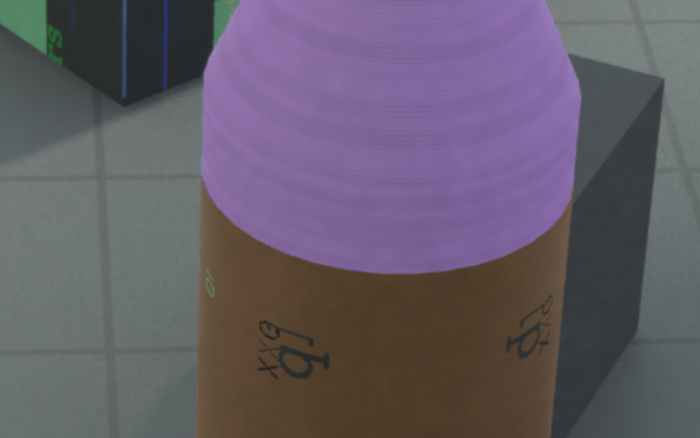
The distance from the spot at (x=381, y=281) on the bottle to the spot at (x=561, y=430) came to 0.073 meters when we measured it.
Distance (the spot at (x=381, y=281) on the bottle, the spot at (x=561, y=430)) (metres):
0.073
